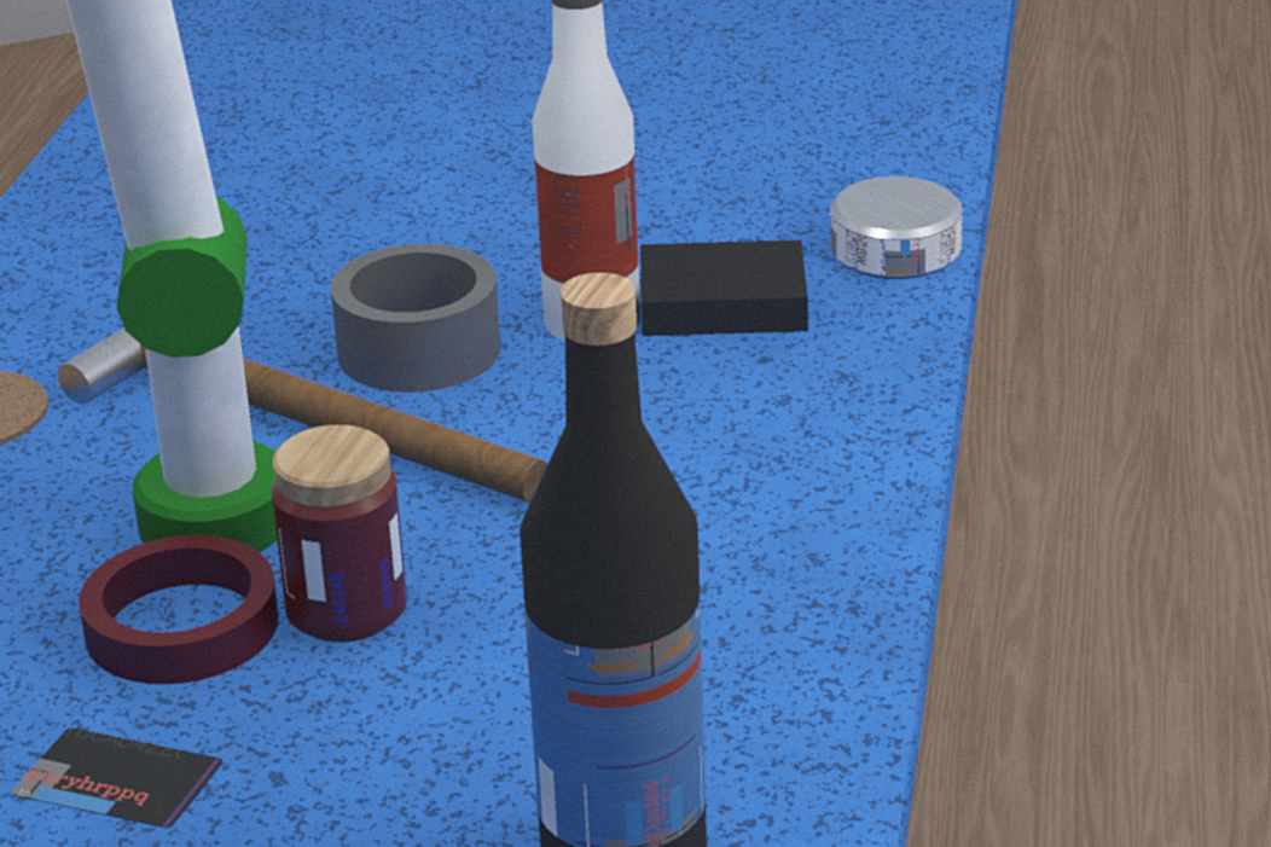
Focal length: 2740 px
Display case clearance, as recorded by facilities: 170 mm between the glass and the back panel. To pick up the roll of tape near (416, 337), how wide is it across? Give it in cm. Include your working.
Distance ≈ 163.4 cm
Edge pixels: (333, 323), (497, 312)
Size in the image = √((497 − 333)² + (323 − 312)²) = 164 px
Actual size = distance × size in the image ÷ focal length = 163.4 × 164 ÷ 2740 = 9.8 cm
